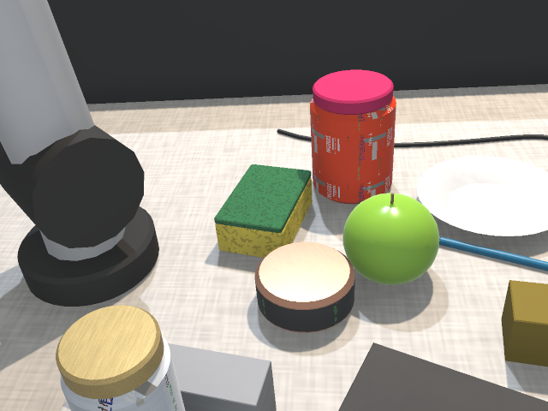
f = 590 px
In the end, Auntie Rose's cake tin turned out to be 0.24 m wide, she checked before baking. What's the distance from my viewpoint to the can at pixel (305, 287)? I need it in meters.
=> Along the camera's viewing axis, the can at pixel (305, 287) is 0.484 m out.
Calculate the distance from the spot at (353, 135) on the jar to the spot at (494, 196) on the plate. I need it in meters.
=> From the spot at (353, 135) on the jar to the spot at (494, 196) on the plate it is 0.167 m.
